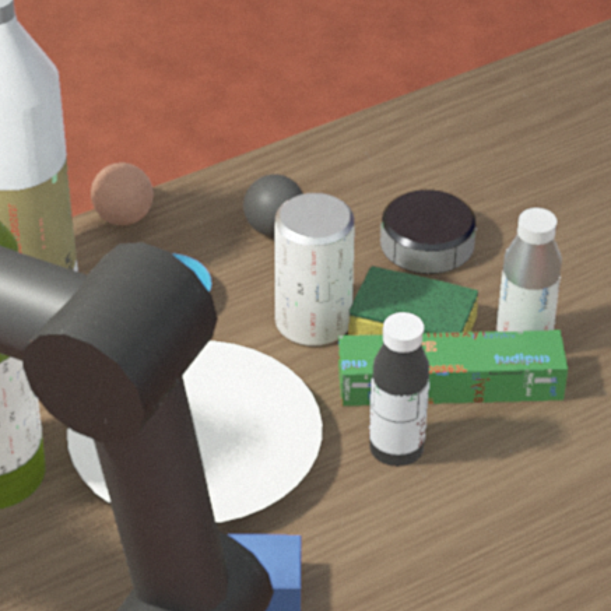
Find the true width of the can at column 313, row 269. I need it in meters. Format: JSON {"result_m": 0.06}
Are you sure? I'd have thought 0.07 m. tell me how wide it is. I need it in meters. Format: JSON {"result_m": 0.06}
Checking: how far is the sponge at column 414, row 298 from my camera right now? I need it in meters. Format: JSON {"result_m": 1.72}
